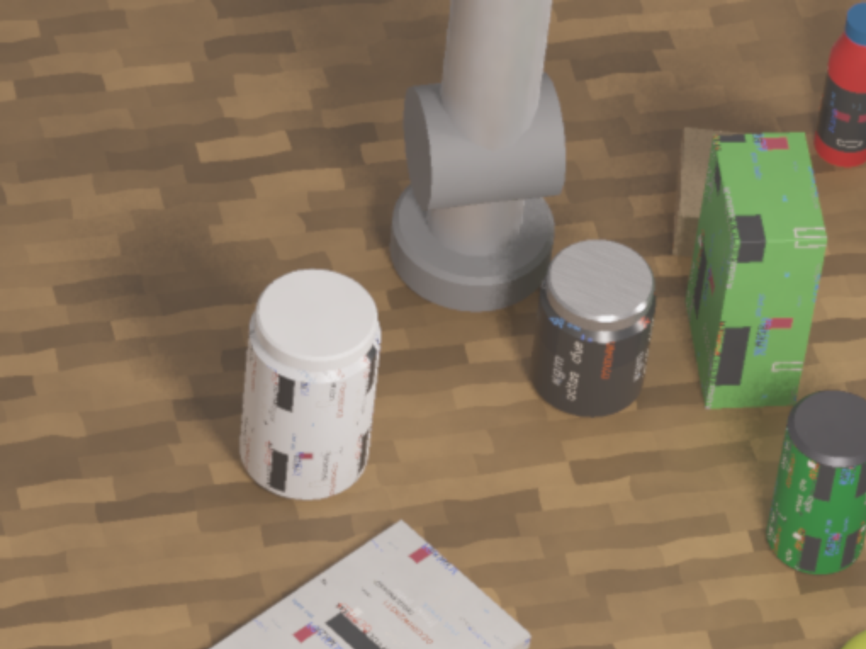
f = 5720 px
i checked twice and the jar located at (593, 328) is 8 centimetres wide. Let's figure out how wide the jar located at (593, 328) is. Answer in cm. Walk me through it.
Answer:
Real size ≈ 8.0 cm (your figure)
Answer: 8.0 cm
